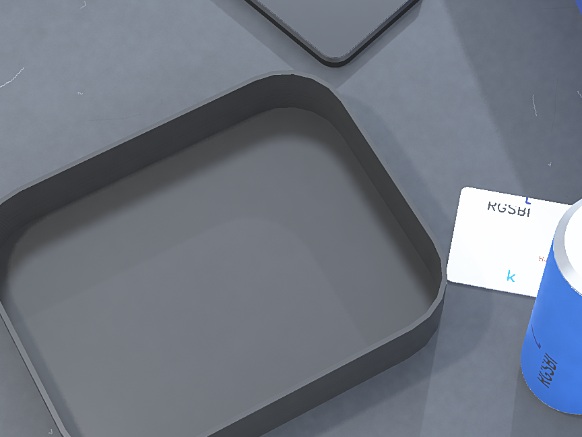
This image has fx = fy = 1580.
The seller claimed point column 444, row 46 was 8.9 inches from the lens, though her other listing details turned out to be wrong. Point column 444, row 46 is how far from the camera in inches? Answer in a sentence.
The depth is 33.4 inches.
